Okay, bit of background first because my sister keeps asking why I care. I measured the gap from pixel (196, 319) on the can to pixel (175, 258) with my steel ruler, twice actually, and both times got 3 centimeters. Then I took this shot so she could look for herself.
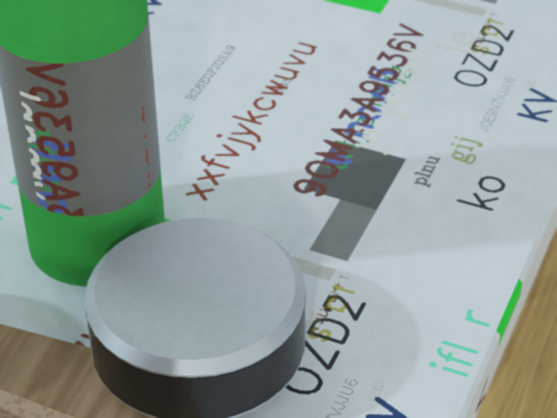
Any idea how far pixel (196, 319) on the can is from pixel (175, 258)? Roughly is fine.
3 centimeters
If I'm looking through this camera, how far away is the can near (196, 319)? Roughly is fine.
44 centimeters
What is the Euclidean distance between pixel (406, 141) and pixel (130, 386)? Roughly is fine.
18 centimeters
